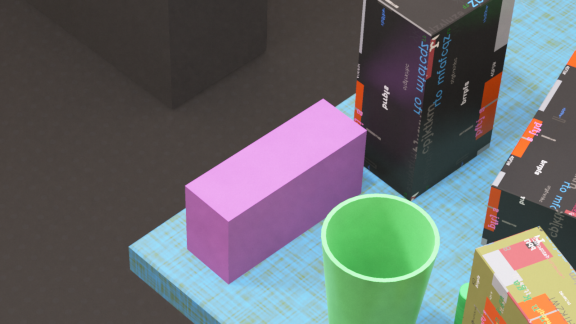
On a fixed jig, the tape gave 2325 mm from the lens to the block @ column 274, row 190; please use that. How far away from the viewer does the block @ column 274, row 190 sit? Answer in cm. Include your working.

Depth = 232.5 cm (from the question)
There's nothing to calculate: the depth is 232.5 cm.
